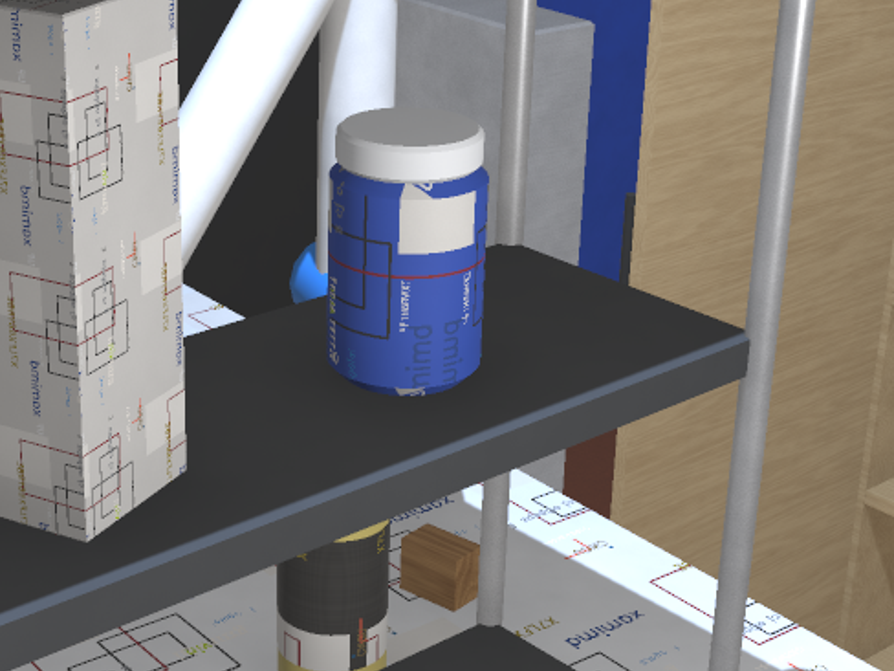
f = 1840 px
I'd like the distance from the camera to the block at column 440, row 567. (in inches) Approximately 40.9 in
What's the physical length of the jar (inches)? Approximately 4.5 in
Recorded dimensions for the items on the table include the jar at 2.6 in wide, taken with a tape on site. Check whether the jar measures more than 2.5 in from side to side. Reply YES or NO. YES
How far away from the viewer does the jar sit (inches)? Approximately 29.9 in
